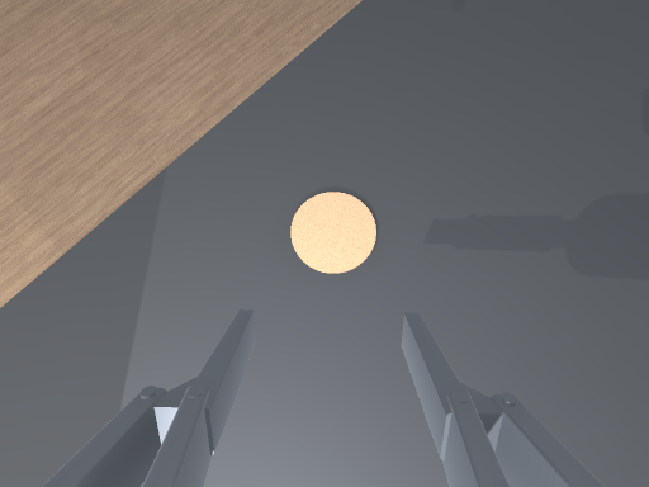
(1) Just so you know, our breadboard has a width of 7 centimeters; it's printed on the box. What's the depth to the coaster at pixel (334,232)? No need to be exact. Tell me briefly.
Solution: About 33 centimeters.
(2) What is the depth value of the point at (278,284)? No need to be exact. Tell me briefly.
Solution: Close to 32 centimeters.
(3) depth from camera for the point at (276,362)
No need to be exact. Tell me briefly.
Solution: I'd say 30 centimeters.
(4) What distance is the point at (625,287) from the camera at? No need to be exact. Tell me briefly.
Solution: Approximately 31 centimeters.
